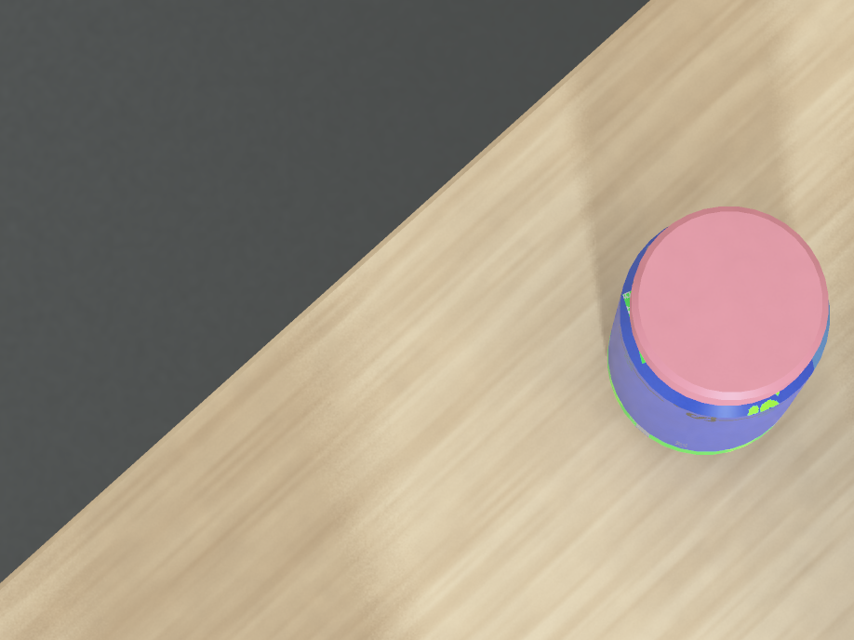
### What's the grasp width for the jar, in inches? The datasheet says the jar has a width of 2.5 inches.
2.5

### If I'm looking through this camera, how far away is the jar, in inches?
34.8

